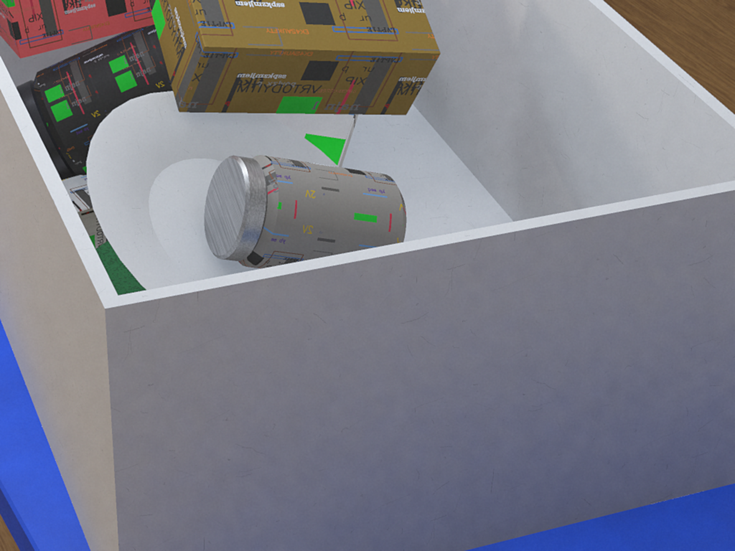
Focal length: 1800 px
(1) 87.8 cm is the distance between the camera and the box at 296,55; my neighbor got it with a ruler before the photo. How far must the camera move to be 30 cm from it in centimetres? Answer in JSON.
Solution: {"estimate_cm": 57.8}
